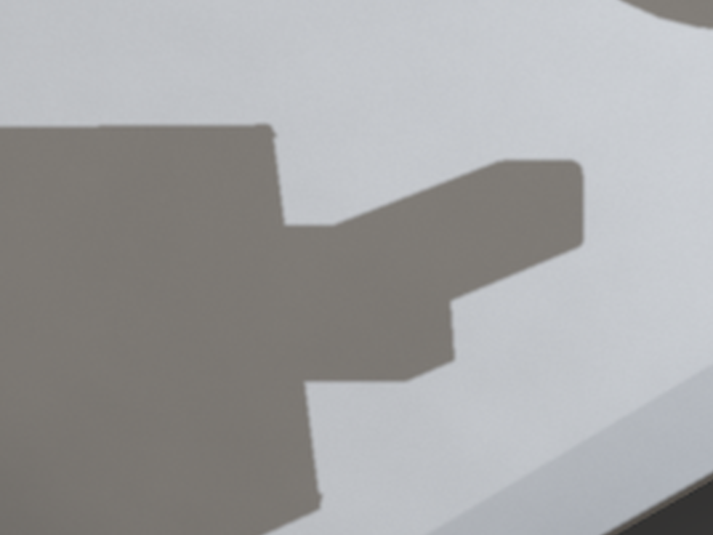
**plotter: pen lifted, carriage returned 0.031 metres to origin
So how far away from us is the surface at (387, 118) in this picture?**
About 0.279 metres.

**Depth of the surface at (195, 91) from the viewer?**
About 0.282 metres.

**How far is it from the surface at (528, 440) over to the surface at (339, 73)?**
About 0.08 metres.

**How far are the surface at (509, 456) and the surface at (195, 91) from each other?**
About 0.09 metres.

